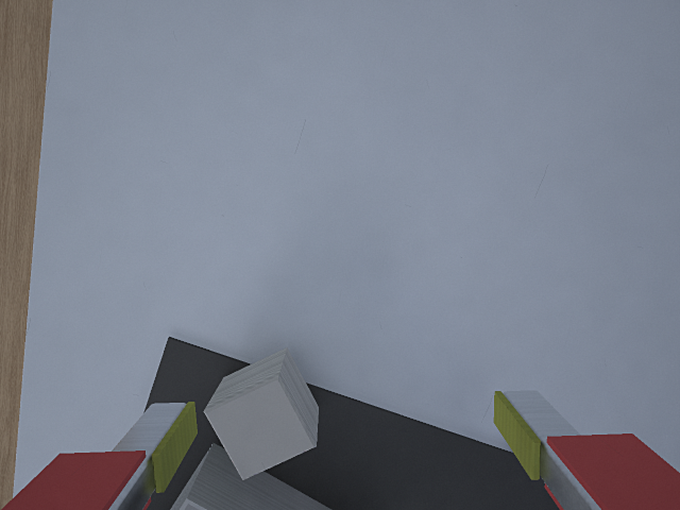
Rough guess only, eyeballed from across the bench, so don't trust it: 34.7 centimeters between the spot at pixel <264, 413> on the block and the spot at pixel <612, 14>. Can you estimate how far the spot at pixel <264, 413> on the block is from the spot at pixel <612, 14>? ~32 centimeters
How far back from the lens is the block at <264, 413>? ~24.1 centimeters
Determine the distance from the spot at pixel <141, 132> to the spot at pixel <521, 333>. ~28.2 centimeters
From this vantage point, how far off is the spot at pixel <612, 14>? ~26.3 centimeters
